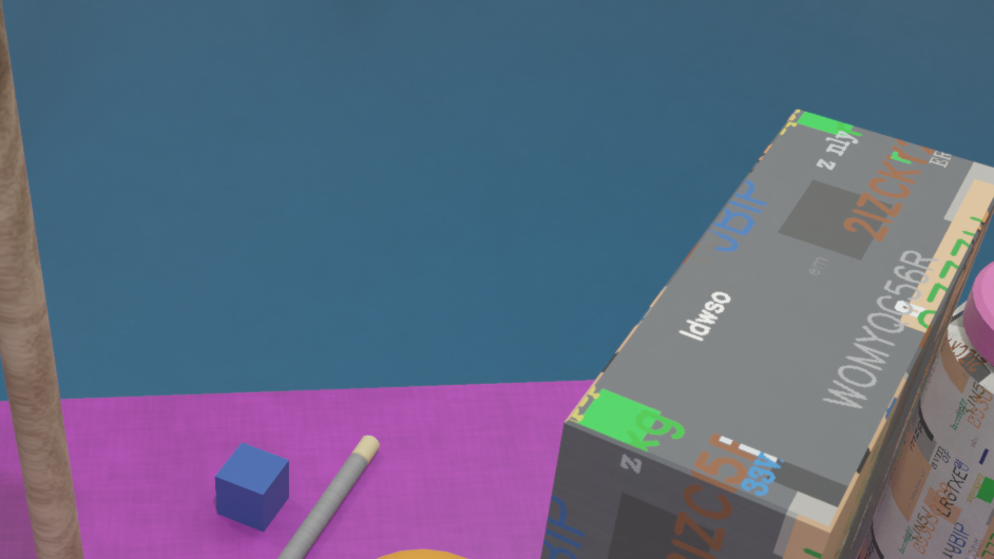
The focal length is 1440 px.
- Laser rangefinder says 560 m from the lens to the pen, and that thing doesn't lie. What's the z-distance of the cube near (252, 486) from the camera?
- 568 mm
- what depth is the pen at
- 560 m can't be right. It looks like about 563 mm.
